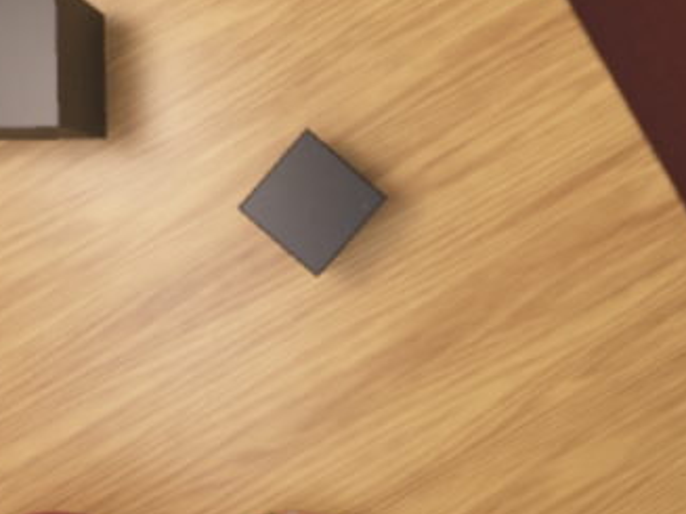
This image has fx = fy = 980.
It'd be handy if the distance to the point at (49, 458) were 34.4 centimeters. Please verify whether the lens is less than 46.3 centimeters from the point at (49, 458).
Yep.
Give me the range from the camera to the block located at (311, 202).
Approx. 35.3 centimeters.
